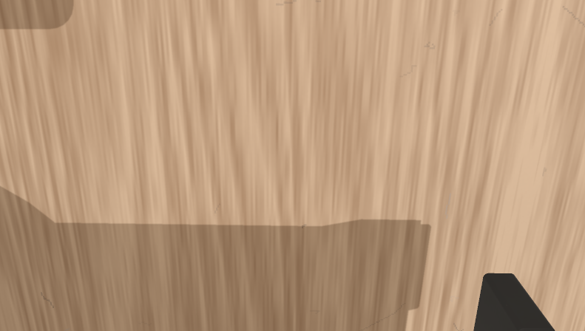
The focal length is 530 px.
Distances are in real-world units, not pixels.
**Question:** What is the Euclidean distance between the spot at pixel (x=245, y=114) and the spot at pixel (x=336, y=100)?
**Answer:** 0.022 m

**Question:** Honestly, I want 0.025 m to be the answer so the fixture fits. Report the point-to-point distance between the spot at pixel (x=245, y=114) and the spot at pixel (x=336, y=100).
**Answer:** 0.022 m

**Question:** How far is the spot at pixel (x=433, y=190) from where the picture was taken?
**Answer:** 0.133 m

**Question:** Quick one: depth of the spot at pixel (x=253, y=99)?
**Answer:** 0.123 m

